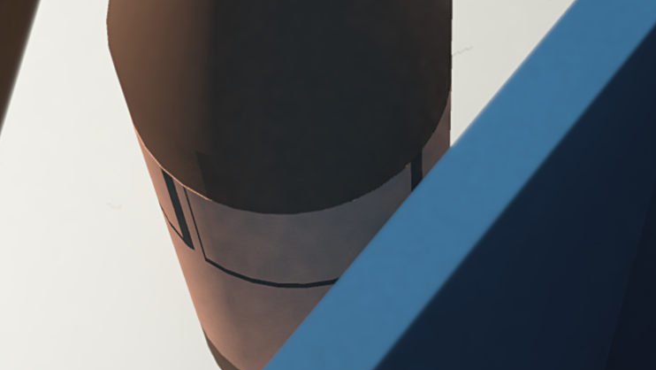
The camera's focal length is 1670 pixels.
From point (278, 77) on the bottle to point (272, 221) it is 3.2 cm.
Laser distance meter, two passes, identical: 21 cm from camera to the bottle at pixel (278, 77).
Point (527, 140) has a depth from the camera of 14.8 cm.
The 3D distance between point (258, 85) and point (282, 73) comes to 0.4 cm.
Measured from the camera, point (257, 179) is 22.4 cm away.
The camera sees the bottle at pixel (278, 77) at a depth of 21 cm.
